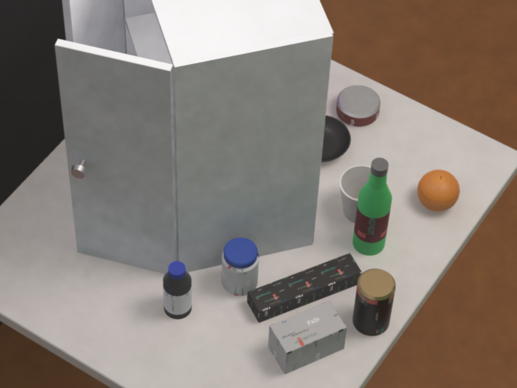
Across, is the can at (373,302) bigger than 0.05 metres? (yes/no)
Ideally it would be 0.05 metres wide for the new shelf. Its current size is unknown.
Yes
